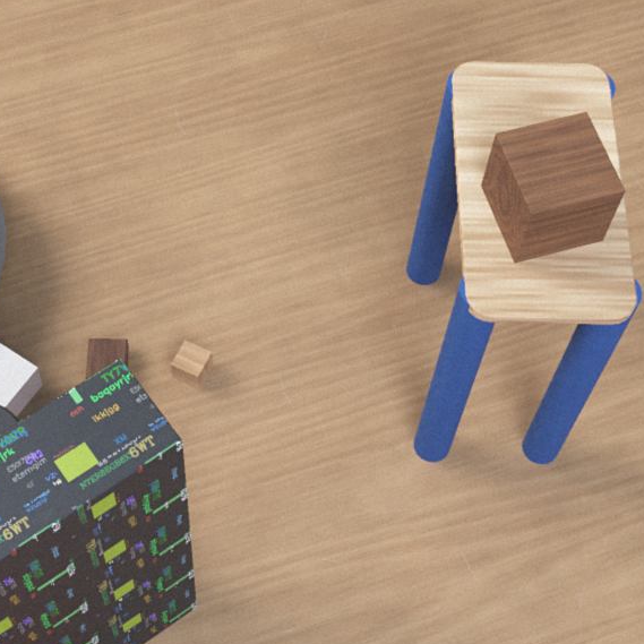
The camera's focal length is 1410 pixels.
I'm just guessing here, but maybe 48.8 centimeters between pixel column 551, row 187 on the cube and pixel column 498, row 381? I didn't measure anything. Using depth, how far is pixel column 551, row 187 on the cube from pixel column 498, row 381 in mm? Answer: 284 millimetres
